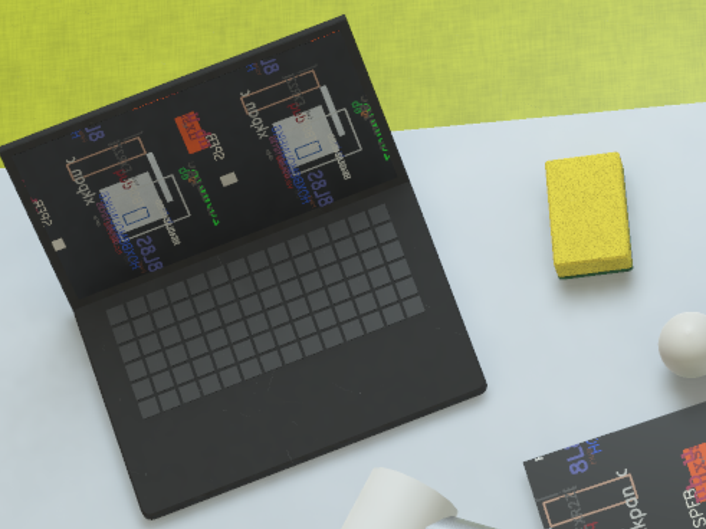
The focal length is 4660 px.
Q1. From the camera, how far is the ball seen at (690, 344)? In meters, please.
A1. 3.95 m

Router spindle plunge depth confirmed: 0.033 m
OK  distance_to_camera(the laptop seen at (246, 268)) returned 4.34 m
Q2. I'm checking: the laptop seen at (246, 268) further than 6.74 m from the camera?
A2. no

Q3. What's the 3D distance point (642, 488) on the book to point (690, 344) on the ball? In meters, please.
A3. 0.14 m

